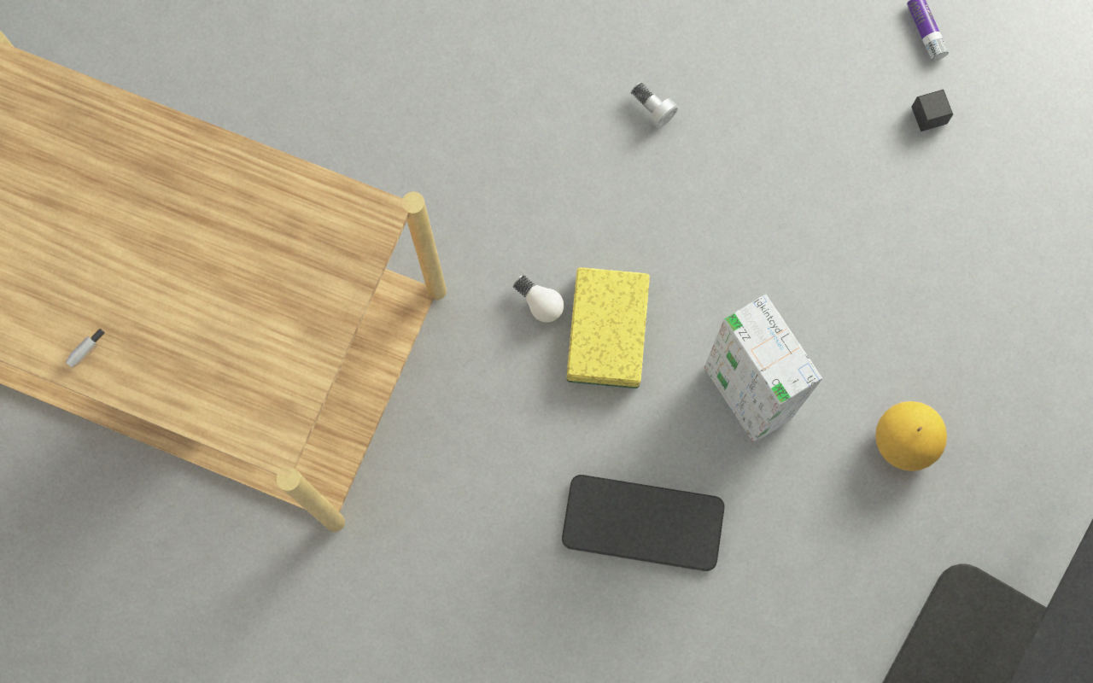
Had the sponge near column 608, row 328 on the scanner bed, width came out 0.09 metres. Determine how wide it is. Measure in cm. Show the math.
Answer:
Actual span: about 9.0 cm (from the question)
Answer: 9.0 cm
